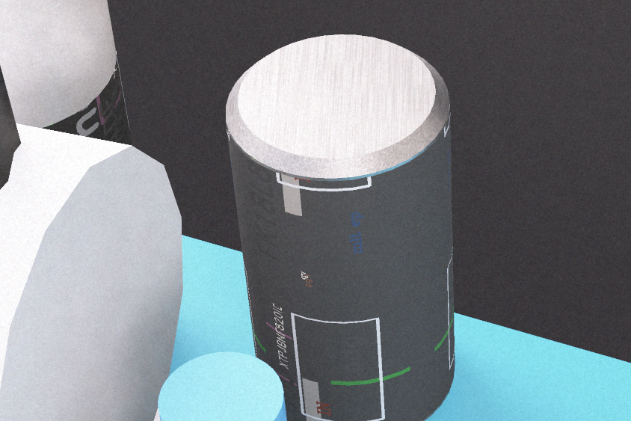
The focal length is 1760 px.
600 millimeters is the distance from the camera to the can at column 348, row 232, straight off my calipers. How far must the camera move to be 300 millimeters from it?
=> 300 millimeters.
